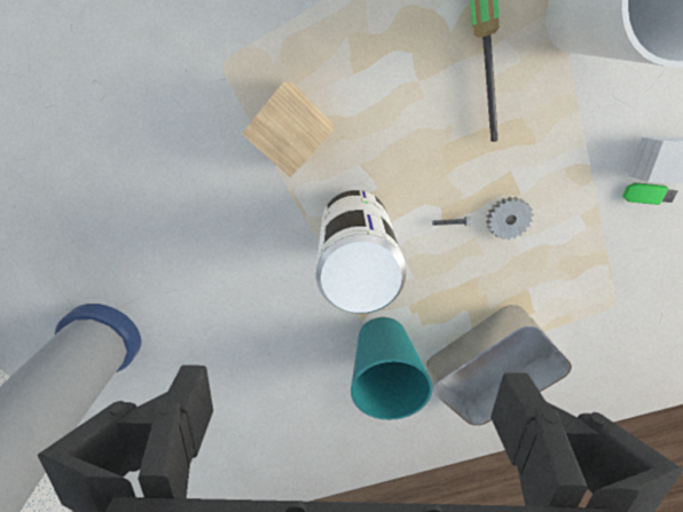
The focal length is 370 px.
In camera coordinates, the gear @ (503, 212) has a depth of 14.3 inches.
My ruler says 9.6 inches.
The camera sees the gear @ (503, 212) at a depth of 9.6 inches.
